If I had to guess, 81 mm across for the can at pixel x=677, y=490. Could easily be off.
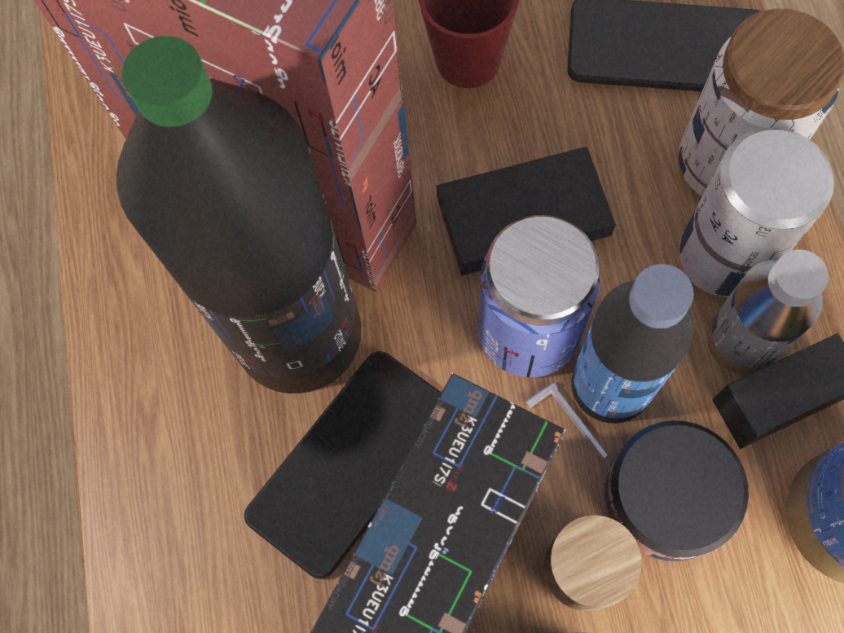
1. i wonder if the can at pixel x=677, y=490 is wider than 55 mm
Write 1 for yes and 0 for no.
1
